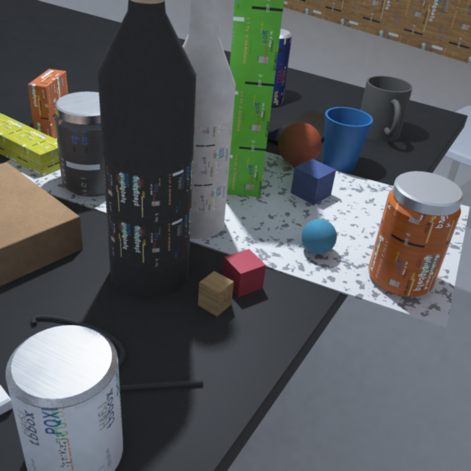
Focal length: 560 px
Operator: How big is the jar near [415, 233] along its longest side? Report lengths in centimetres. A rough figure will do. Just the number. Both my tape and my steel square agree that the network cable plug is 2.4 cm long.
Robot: 14
